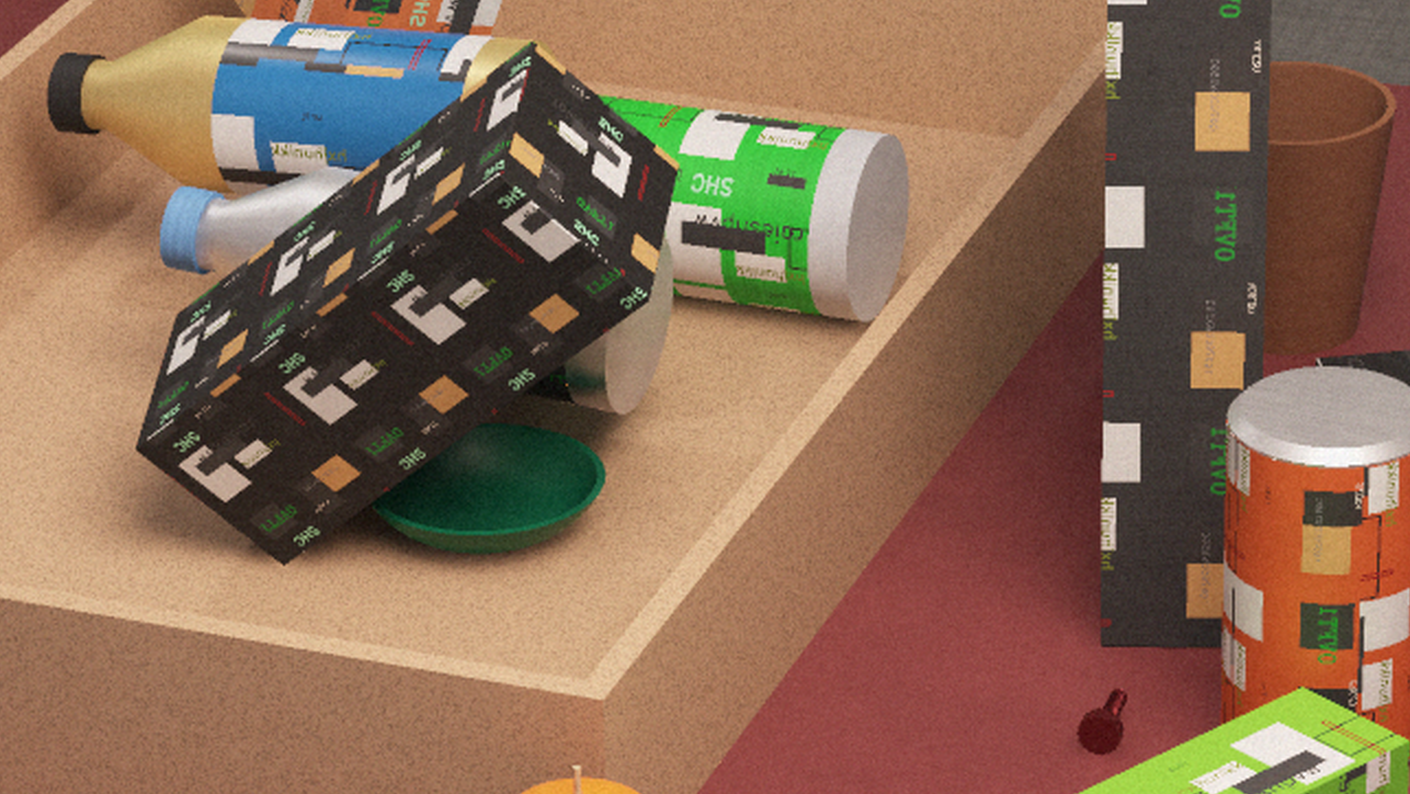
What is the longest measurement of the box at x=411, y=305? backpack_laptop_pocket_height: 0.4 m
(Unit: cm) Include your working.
Distance from the camera ~ 209.2 cm
Edges: (182, 484), (639, 132)
Size in the image = sqrt((639 - 182)**2 + (484 - 132)**2) = 577 px
Focal length ~ 6210 px
Actual size = distance from the camera * size in the image / focal length = 209.2 * 577 / 6210 = 19.4 cm
